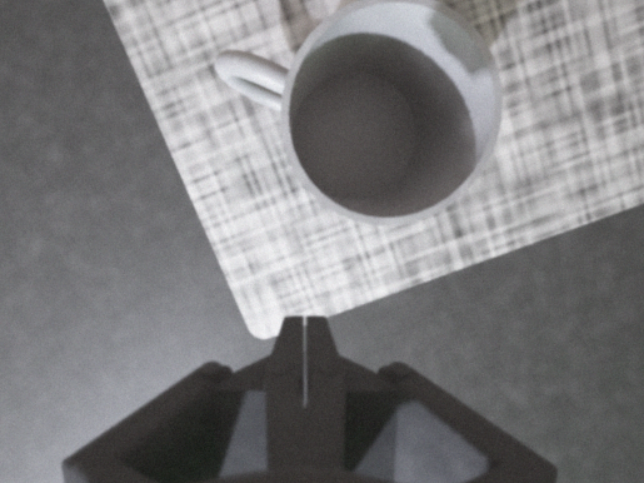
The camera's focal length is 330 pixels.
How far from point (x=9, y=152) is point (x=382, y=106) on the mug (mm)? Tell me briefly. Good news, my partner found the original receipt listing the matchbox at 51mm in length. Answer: The vector from point (x=382, y=106) on the mug to point (x=9, y=152) has a length of 237mm.
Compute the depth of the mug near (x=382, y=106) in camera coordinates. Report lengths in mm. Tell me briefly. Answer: The z-distance from the camera to the mug near (x=382, y=106) is 204mm.
